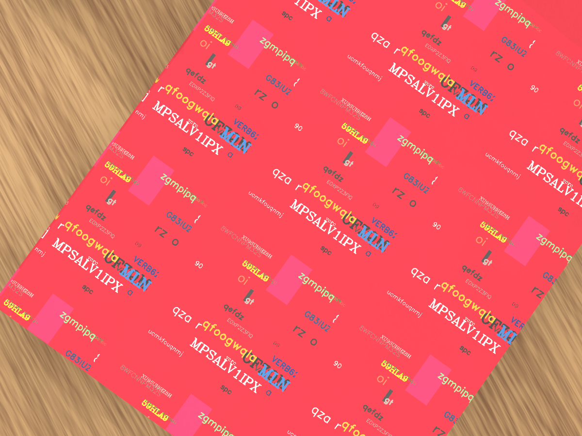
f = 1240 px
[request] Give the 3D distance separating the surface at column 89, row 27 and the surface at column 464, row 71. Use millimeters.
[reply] Just about 147 millimetres.
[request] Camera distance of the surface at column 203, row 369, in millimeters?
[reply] Looks like 458 millimetres.
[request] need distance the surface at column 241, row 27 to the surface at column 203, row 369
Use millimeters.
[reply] Somewhere around 129 millimetres.
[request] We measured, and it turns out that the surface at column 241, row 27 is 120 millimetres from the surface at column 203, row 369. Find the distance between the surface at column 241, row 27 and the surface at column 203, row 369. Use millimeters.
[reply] You said it's 120 millimetres.
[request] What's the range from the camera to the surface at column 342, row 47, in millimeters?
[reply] Depth: 434 millimetres.
